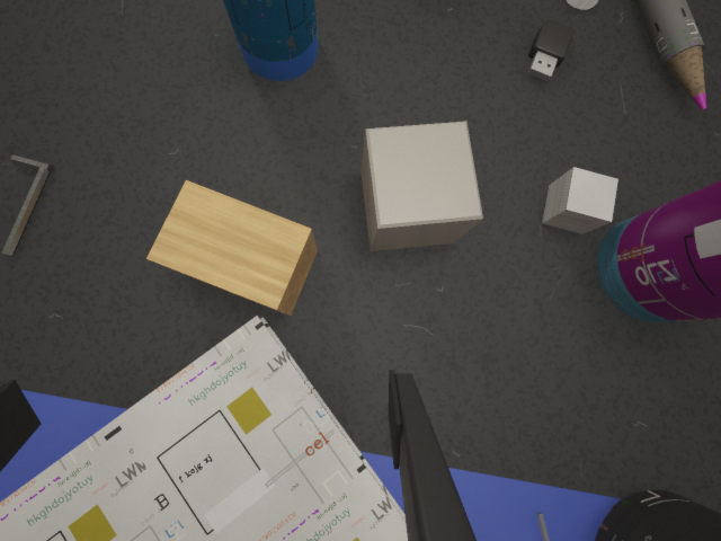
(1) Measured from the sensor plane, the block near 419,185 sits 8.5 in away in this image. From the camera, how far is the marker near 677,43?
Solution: 11.3 in
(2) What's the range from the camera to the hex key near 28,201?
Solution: 10.2 in
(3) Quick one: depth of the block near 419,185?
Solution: 8.5 in
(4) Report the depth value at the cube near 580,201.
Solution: 9.9 in
